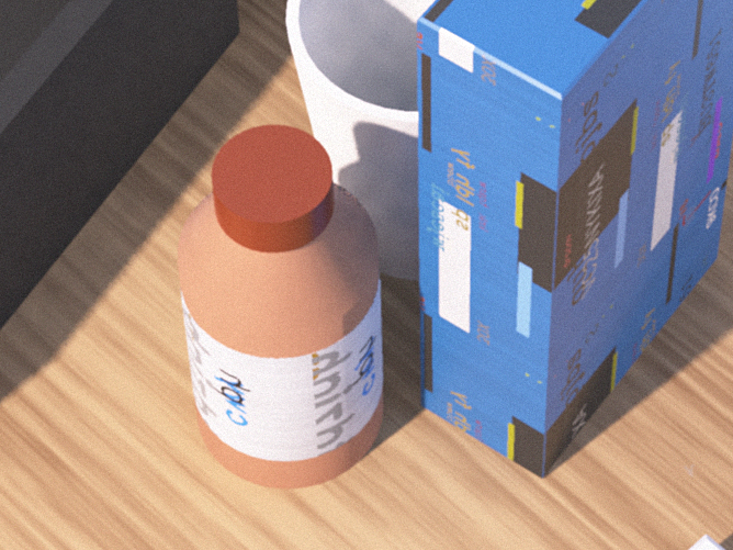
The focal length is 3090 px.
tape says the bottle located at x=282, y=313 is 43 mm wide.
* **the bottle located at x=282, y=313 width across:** 43 mm.
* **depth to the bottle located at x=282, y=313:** 663 mm.
